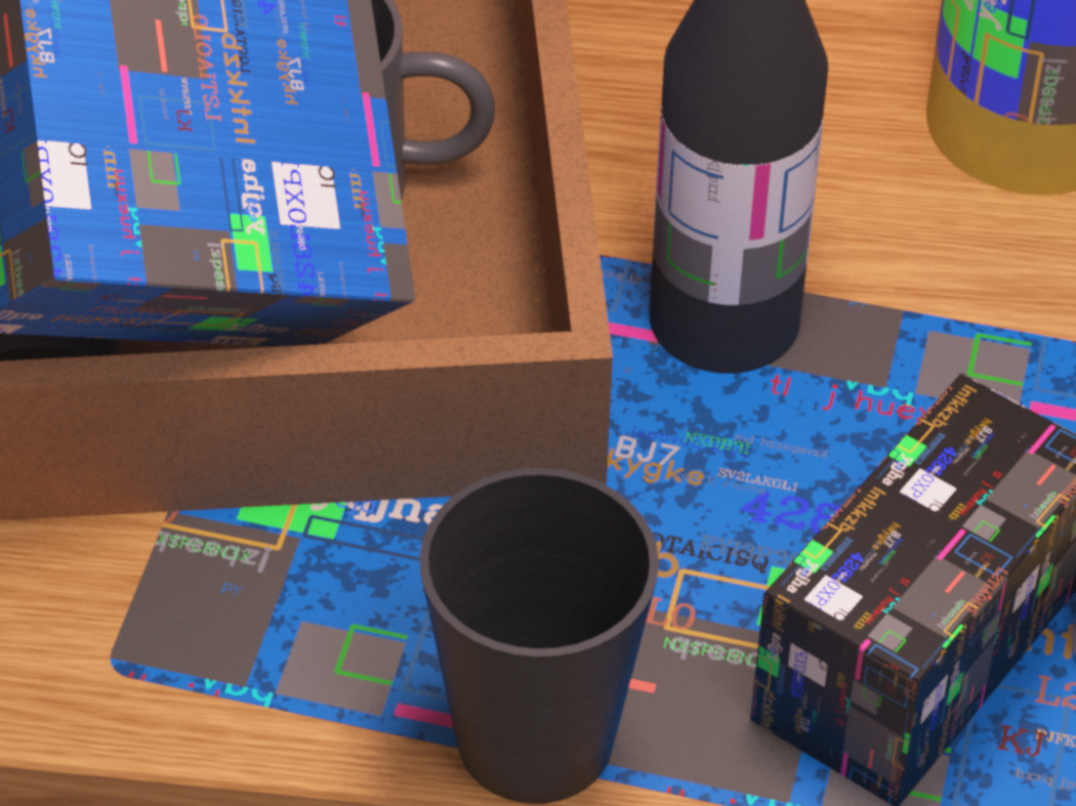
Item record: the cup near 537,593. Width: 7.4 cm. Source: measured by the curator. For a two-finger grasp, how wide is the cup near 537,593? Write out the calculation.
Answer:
True size = 7.4 cm (from the question)
No estimate is needed, so the answer is 7.4 cm.
